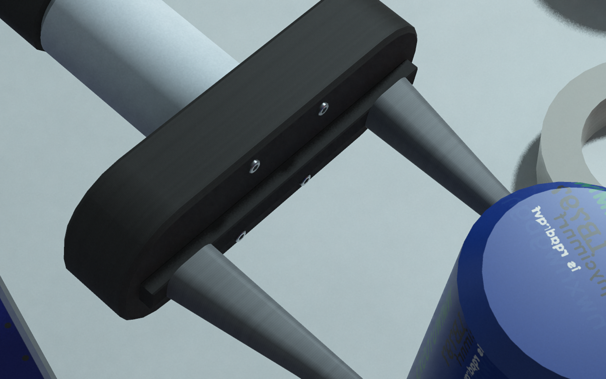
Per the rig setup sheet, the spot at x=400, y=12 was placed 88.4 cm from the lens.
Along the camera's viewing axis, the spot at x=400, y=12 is 88.4 cm out.
